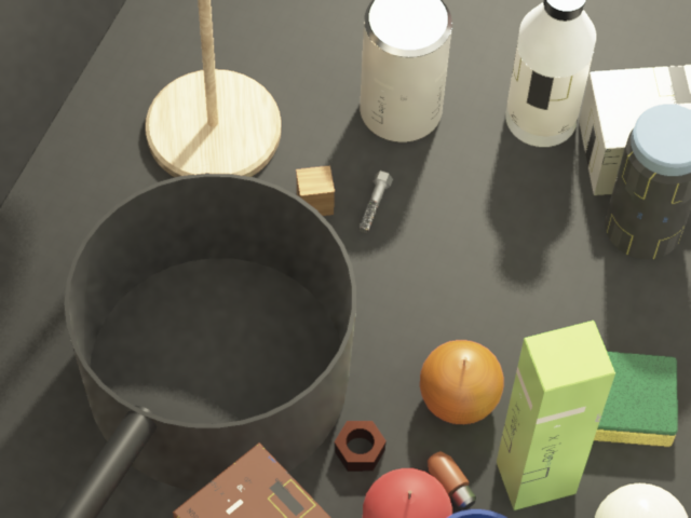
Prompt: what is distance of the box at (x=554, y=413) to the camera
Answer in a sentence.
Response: I'd estimate 118.1 cm.

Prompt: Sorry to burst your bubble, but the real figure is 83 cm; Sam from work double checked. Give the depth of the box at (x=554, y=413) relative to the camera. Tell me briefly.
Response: Using the given value, 83 cm.

